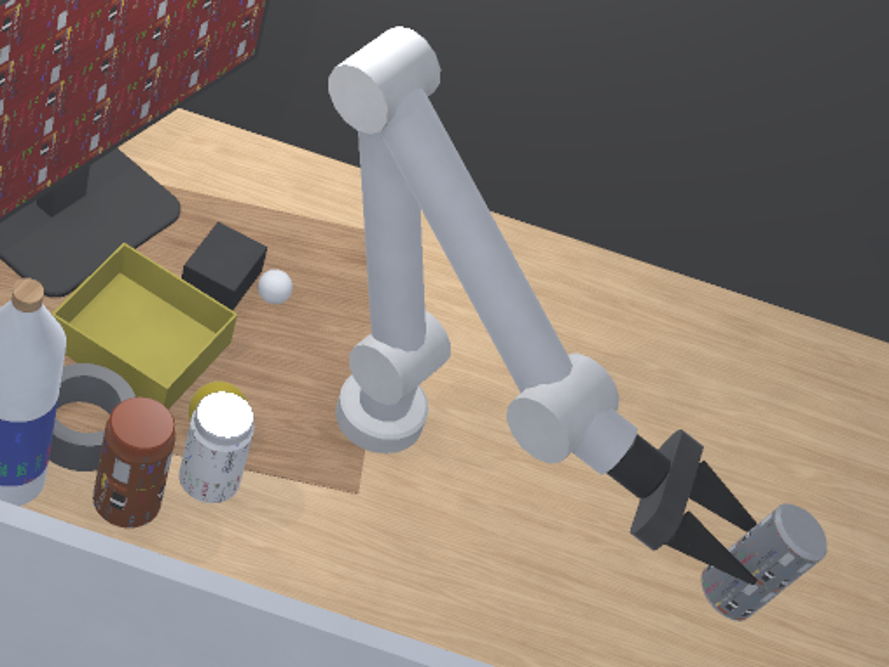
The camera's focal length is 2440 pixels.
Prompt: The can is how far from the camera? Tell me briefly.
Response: Estimated at 2.38 m.

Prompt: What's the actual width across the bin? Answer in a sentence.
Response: I'd put it at 0.17 m.

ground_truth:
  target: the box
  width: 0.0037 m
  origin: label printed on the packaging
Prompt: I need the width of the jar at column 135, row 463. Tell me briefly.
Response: Looks like 0.07 m.

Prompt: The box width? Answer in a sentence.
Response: It looks closer to 0.08 m, so I'd double-check that 0.0037 m.

